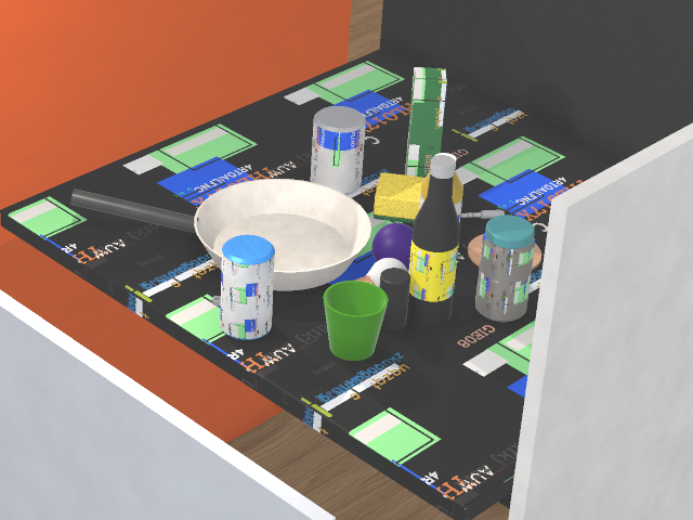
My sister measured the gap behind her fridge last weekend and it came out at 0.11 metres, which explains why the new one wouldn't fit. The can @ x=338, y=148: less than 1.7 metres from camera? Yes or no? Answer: No.
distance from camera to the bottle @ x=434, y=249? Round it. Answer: 2.4 metres.
